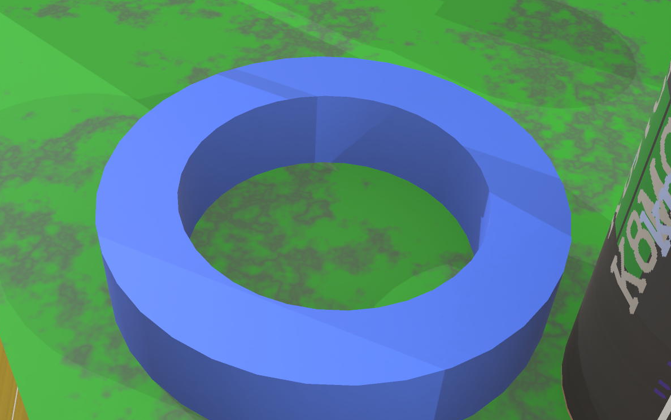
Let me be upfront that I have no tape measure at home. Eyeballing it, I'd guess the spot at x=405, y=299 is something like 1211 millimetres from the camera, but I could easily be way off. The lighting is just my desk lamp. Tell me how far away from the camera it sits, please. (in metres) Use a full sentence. Measured from the camera, the spot at x=405, y=299 is 0.221 m away.
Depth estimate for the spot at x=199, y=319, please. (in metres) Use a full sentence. The distance from the camera to the spot at x=199, y=319 is 0.183 m.
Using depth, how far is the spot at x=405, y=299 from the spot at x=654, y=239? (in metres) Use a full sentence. The spot at x=405, y=299 and the spot at x=654, y=239 are 0.081 m apart.
